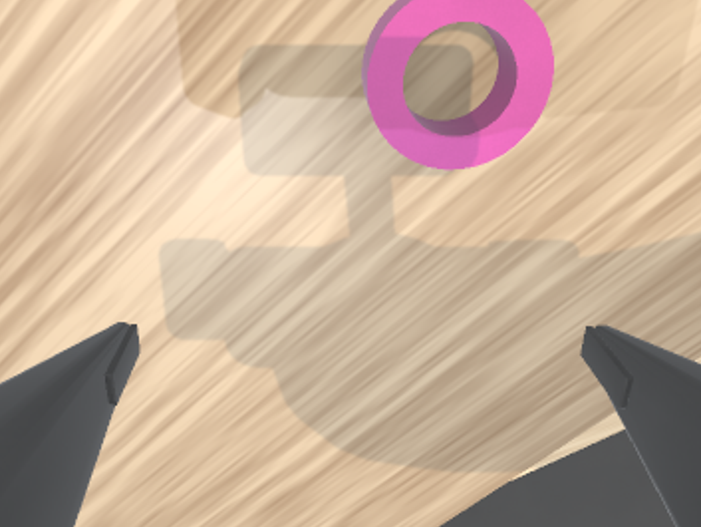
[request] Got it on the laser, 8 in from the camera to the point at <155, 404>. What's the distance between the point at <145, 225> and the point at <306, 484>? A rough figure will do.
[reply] About 4 in
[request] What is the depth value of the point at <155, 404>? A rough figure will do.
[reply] 8 in
